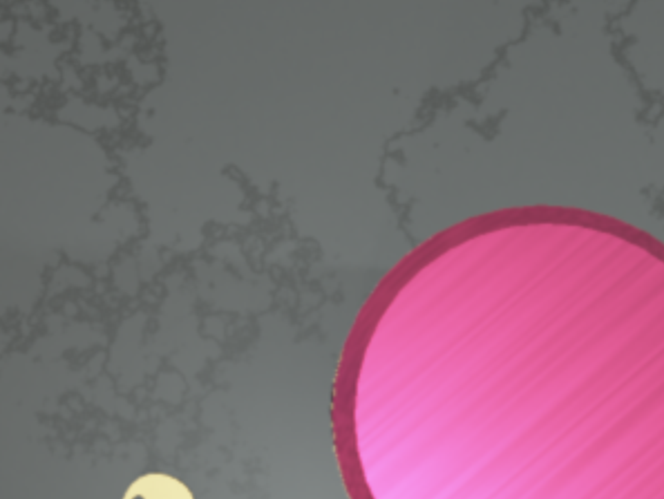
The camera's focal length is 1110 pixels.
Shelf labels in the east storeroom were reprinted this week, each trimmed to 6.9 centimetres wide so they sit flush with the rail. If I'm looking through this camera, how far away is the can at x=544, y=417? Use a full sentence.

The can at x=544, y=417 has a depth from the camera of 18.9 centimetres.

